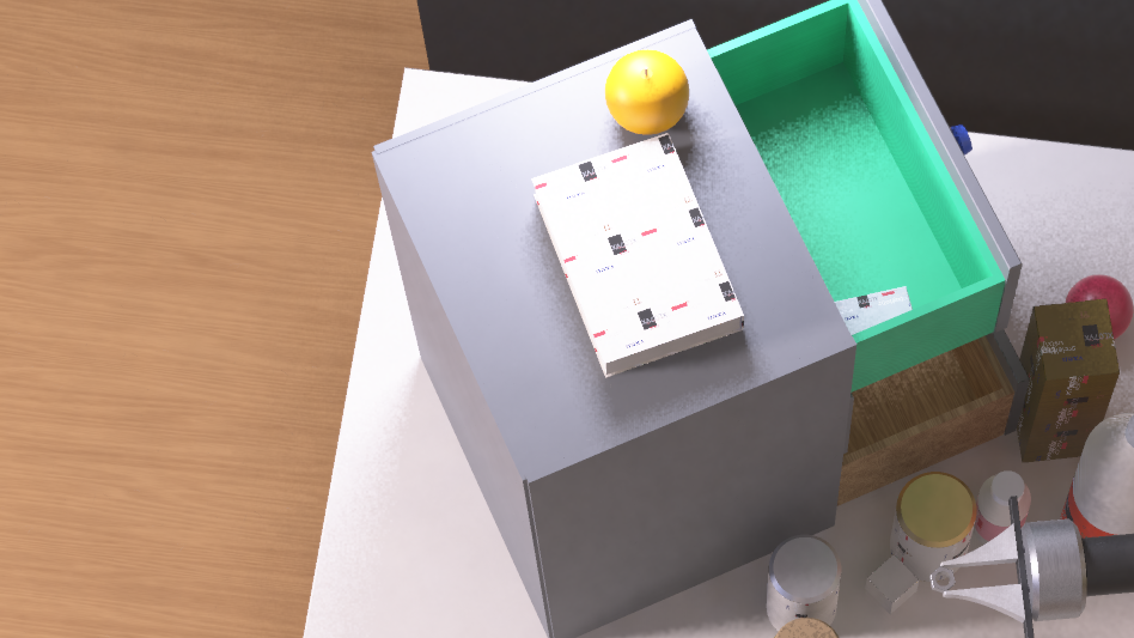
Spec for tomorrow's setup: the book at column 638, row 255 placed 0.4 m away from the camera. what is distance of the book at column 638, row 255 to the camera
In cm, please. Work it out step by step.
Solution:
Actual size ≈ 17.9 cm
Endpoints: (599, 155), (677, 353)
Size in pixels = √((677 - 599)² + (353 - 155)²) = 213 px
Focal length ≈ 2980 px
Distance = focal length × actual size / size in pixels = 2980 × 17.9 / 213 = 250.4 cm
